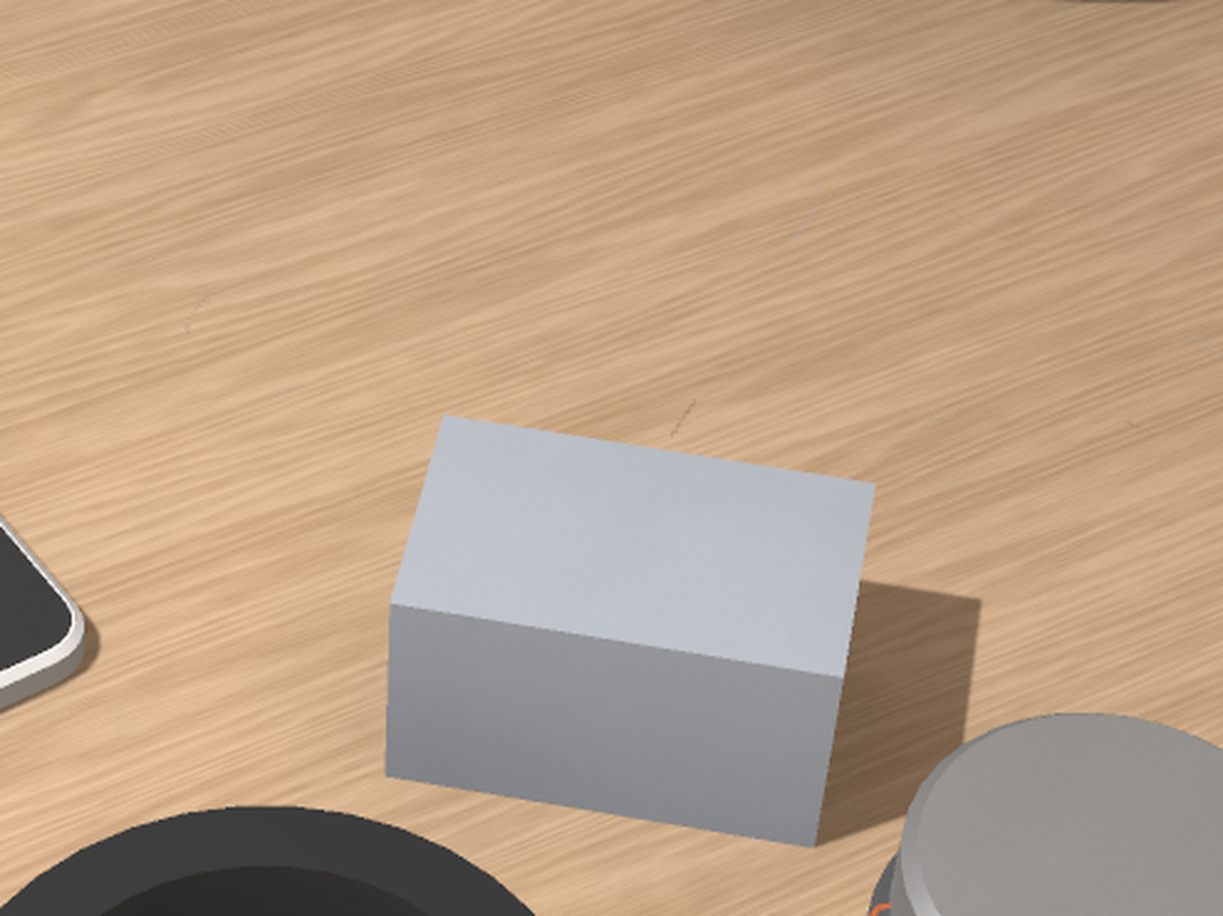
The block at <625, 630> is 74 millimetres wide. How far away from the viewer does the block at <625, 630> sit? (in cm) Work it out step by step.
Physical span = 7.4 cm (given)
Edges: (394, 590), (846, 666)
Span in pixels = sqrt((846 - 394)**2 + (666 - 590)**2) = 458 px
Focal length ~ 3510 px
Distance from the camera = focal length * physical span / span in pixels = 3510 * 7.4 / 458 = 56.7 cm
